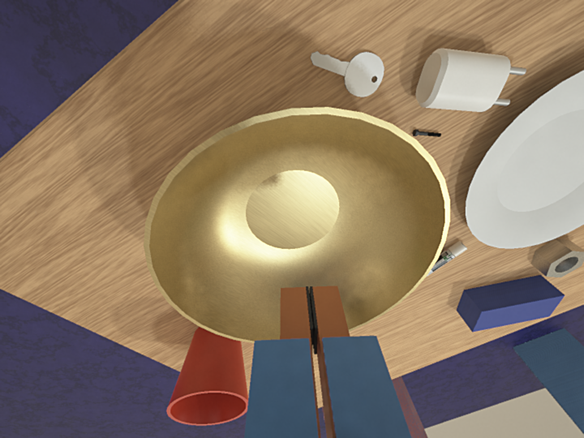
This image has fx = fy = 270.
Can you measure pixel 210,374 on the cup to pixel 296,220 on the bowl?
16.5 centimetres
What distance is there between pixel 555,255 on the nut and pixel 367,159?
26.4 centimetres
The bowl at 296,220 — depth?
23.1 centimetres
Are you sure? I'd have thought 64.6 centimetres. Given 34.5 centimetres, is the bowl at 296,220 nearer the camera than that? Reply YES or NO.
YES
